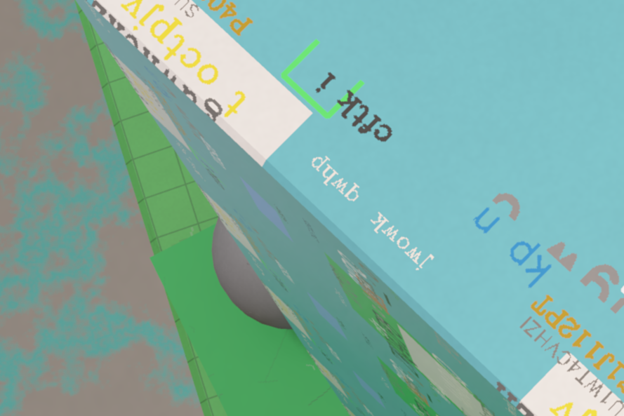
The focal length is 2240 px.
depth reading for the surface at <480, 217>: 234 millimeters
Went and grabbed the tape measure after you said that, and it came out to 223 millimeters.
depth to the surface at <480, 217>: 223 millimeters
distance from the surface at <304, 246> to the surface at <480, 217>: 43 millimeters
